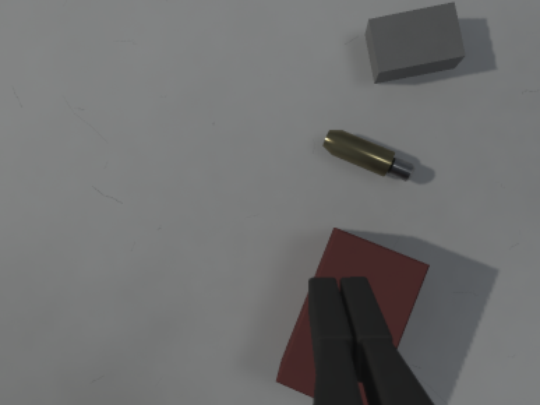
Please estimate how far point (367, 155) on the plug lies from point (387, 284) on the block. 7.3cm
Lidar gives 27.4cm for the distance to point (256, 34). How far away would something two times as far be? 54.8cm
